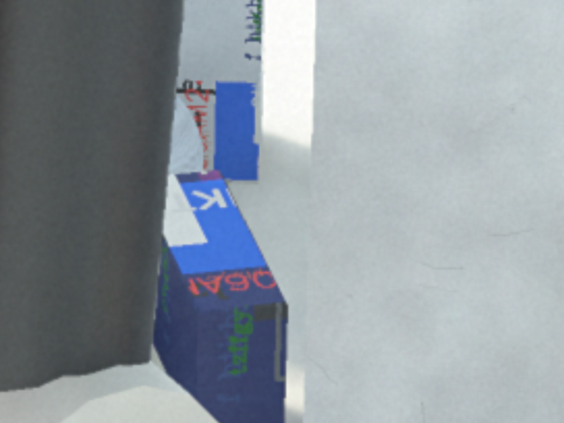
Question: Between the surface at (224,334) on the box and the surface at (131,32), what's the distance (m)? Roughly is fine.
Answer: 0.3 metres

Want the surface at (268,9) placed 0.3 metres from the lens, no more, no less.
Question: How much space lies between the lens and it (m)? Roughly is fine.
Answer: 1.9 metres

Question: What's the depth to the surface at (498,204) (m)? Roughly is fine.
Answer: 1.5 metres

